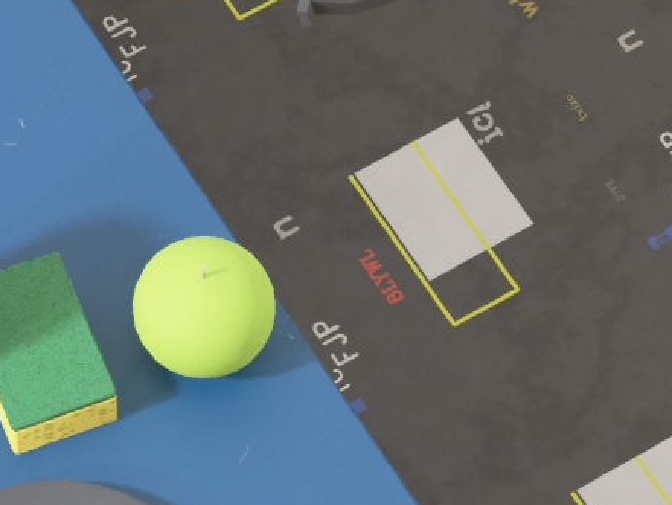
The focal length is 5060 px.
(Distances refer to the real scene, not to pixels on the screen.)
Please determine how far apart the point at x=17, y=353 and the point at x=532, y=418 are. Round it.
Somewhere around 0.8 metres.
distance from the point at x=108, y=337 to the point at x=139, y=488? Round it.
It comes to 0.1 metres.
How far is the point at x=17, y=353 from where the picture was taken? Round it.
Close to 2.9 metres.
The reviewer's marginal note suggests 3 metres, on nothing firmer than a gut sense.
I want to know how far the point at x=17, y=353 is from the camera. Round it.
I'd say 2.9 metres.
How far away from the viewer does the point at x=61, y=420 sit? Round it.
2.9 metres from the camera.
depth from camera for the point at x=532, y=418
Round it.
I'd estimate 3.6 metres.
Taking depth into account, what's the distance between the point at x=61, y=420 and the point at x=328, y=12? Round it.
Straight line: 0.3 metres.
